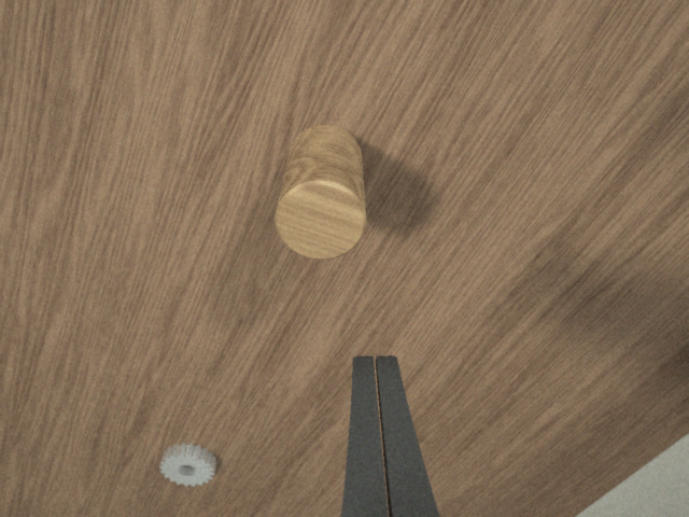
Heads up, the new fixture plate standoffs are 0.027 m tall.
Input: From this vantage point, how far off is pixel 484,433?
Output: I'd estimate 0.433 m.
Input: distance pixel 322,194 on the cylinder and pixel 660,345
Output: 0.297 m or so.
